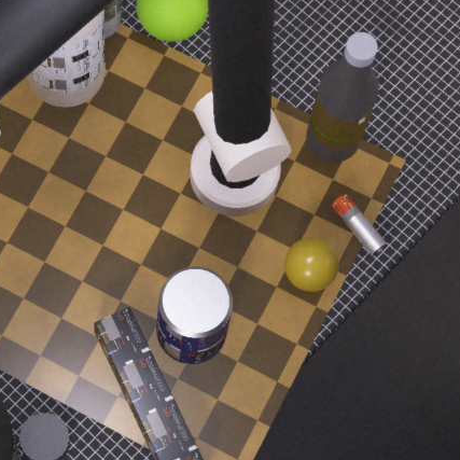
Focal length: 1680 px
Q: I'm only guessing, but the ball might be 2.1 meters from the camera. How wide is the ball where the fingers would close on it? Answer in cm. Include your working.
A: Depth ≈ 174.3 cm
Edge pixels: (293, 245), (330, 282)
Apparent span = √((330 − 293)² + (282 − 245)²) = 52 px
True span = depth × apparent span / focal length = 174.3 × 52 / 1680 = 5.4 cm
